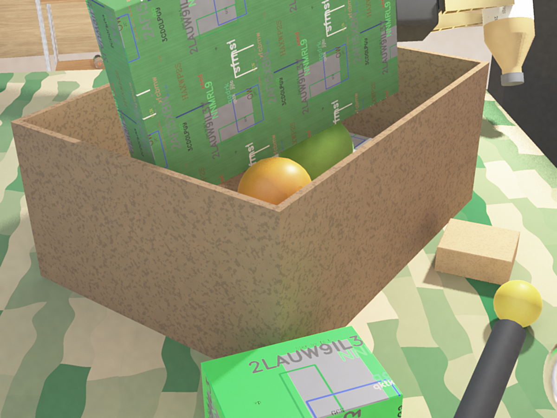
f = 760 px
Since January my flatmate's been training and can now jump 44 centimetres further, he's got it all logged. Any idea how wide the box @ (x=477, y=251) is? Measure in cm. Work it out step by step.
Depth ≈ 75.5 cm
Edge pixels: (439, 243), (514, 259)
Size in the image = √((514 - 439)² + (259 - 243)²) = 77 px
Physical size = depth · size in the image / focal length = 75.5 · 77 / 760 = 7.6 cm
